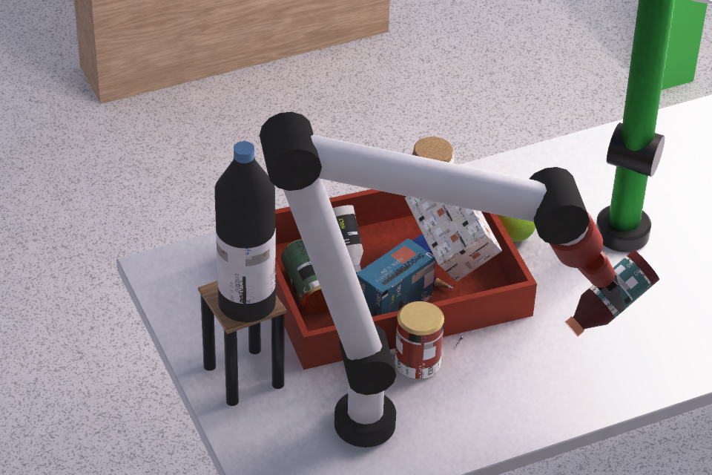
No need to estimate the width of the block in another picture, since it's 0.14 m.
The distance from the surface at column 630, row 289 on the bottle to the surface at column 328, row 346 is 0.51 m.
